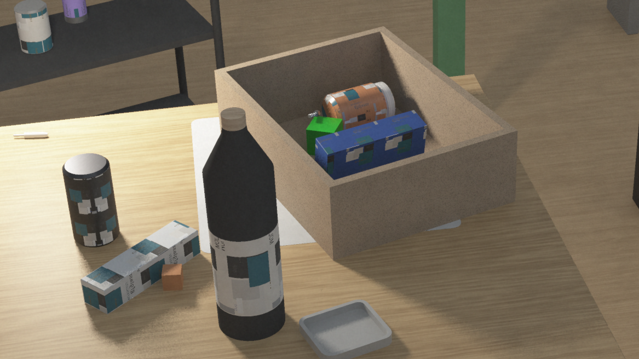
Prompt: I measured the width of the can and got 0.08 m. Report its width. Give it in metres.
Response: 0.08 m

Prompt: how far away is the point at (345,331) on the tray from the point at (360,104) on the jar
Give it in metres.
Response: approximately 0.63 m

